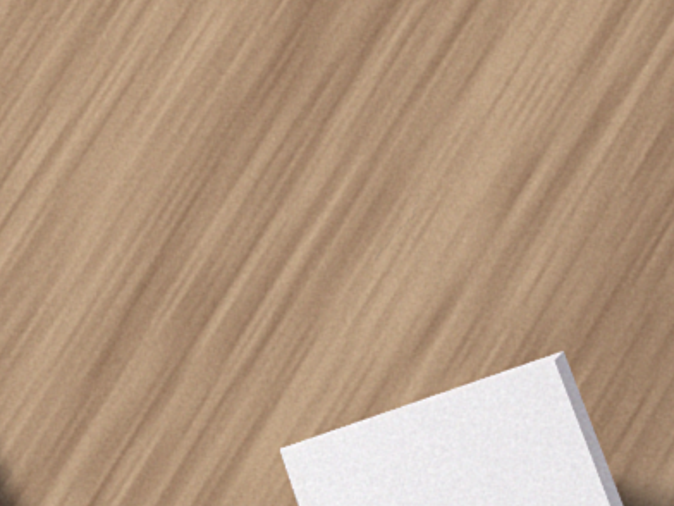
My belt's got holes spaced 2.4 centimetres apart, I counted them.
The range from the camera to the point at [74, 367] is 58.8 centimetres.
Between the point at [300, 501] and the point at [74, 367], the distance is 5.8 centimetres.
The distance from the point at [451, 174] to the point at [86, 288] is 4.8 centimetres.
